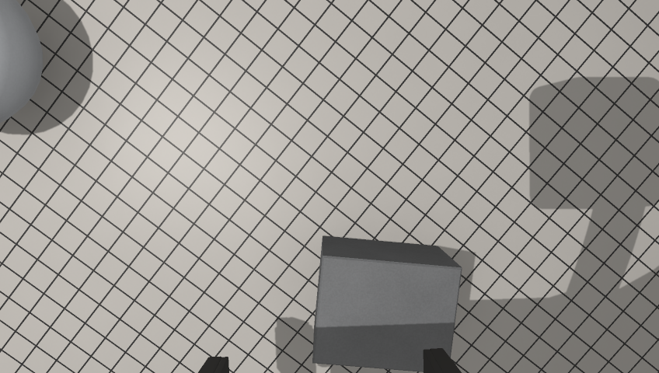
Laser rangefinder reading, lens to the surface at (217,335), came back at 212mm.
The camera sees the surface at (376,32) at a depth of 198mm.
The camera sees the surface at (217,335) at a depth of 212mm.
